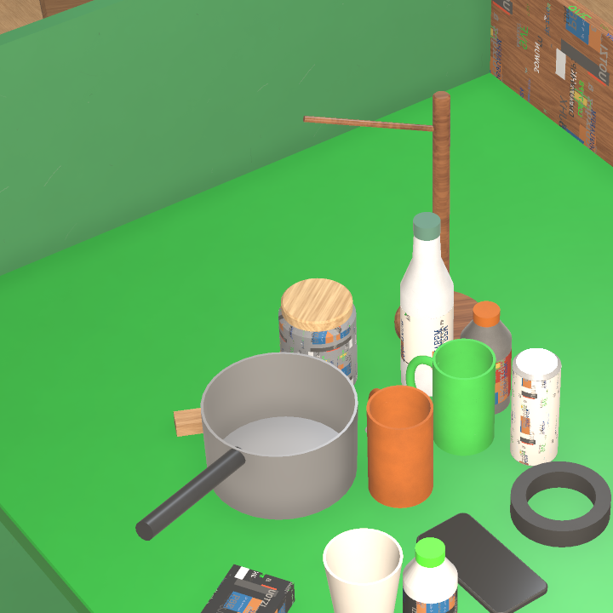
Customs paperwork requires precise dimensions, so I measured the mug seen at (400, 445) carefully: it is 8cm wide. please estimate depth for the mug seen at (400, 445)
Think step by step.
True size = 8.0 cm (given)
Edge pixels: (367, 446), (432, 446)
Size in the image = 432 − 367 = 65 px
Focal length ≈ 2570 px
Depth = focal length × true size ÷ size in the image = 2570 × 8.0 ÷ 65 = 316.3 cm
